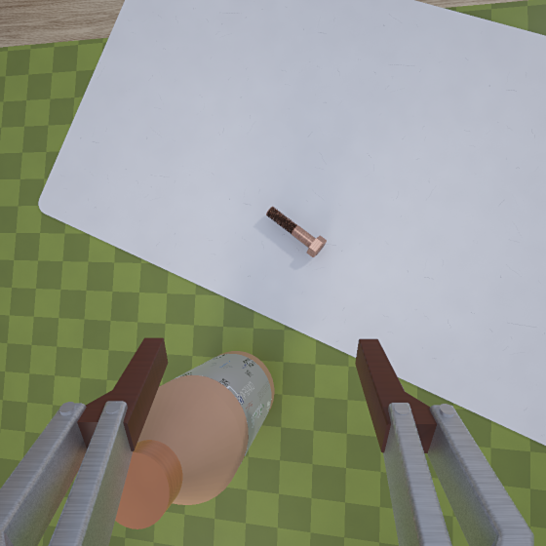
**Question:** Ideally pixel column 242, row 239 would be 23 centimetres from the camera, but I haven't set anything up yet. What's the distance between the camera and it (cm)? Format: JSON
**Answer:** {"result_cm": 30.6}

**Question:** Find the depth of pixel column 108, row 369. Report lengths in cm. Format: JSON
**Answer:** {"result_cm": 32}

